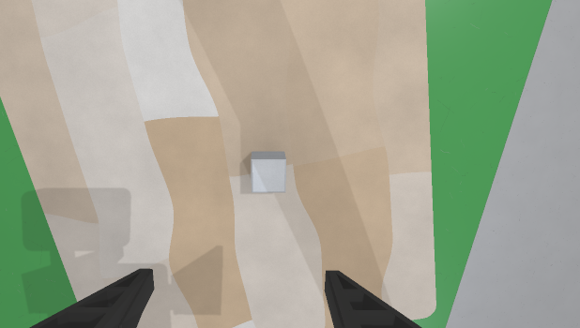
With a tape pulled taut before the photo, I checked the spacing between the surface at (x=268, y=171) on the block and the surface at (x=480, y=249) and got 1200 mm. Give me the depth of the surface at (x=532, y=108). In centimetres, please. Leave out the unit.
116.2
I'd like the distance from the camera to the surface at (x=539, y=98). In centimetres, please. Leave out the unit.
115.5
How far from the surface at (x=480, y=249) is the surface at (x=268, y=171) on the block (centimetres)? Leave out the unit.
120
